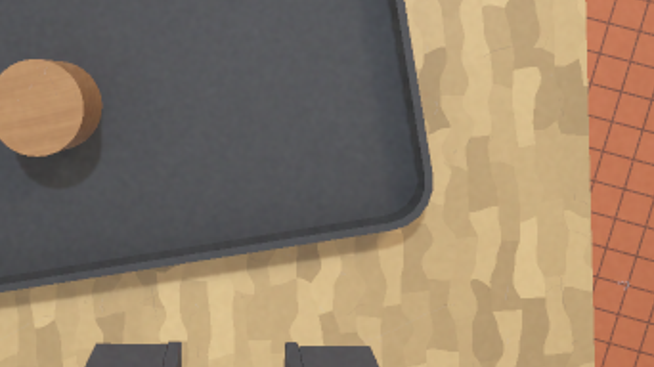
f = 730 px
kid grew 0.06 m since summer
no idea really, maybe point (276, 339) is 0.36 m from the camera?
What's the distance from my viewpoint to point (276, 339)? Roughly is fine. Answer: About 0.28 m
